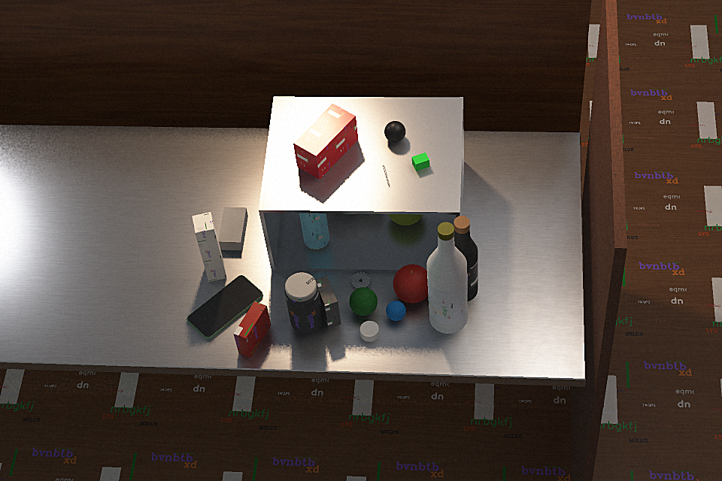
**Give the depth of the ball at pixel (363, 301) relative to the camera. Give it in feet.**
9.1 ft

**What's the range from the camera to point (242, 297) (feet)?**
9.3 ft

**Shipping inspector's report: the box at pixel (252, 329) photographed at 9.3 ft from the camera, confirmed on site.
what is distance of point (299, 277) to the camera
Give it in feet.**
9.3 ft

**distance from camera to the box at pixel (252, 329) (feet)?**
9.3 ft

